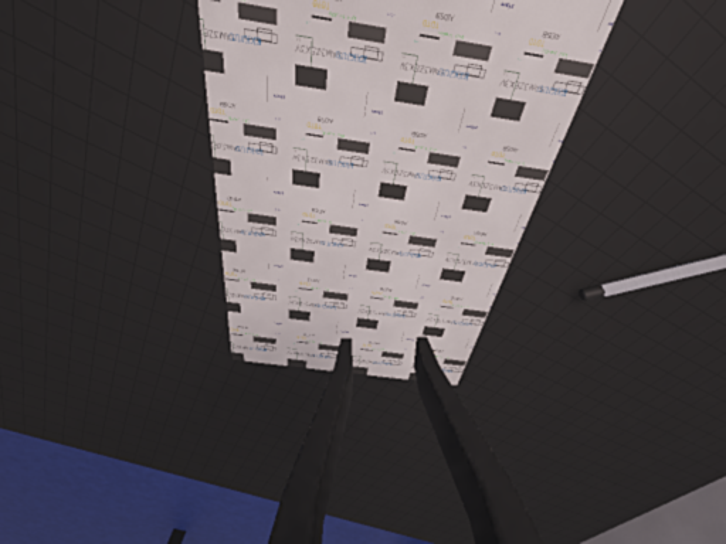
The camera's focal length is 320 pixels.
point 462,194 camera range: 8 in
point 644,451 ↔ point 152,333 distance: 20 in
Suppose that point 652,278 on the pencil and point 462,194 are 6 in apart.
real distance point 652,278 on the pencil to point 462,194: 6 in
